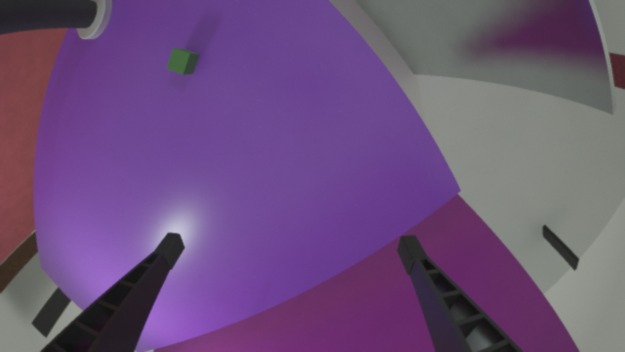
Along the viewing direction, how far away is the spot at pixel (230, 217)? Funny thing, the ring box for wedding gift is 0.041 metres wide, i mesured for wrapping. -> Roughly 0.374 metres.
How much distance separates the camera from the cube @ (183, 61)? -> Roughly 0.244 metres.
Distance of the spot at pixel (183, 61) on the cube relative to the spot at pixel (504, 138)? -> Roughly 1.684 metres.
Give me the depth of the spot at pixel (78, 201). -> Roughly 0.376 metres.
